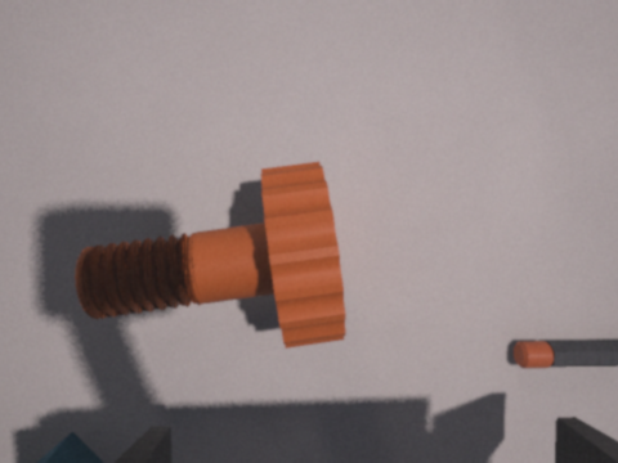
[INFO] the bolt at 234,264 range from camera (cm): 11.2
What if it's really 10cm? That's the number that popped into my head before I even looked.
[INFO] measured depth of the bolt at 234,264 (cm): 11.2
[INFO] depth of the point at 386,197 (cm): 14.6
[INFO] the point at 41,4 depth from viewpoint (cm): 13.6
